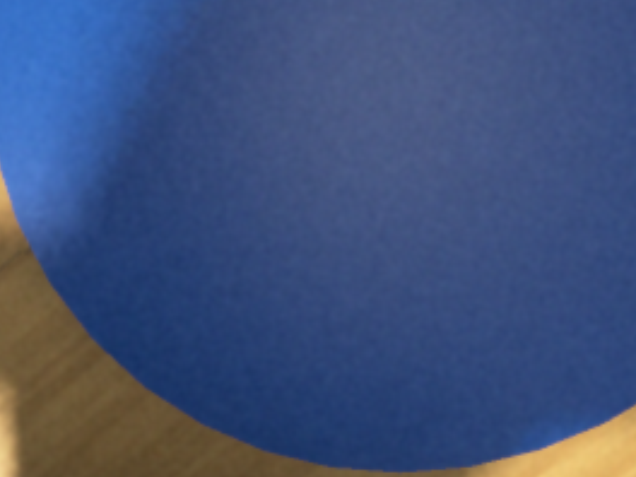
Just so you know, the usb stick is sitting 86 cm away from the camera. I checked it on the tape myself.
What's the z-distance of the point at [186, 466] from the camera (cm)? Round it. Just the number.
12
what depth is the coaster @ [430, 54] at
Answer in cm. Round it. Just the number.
11
